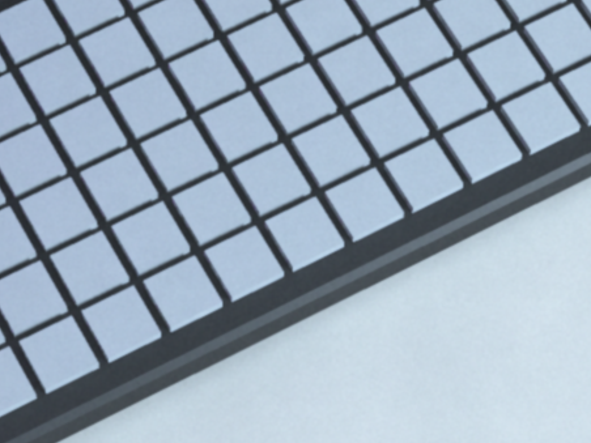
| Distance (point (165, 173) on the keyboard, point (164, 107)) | 2.1 cm |
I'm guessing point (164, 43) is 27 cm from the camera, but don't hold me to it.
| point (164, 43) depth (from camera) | 78.7 cm |
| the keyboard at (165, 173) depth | 76.9 cm |
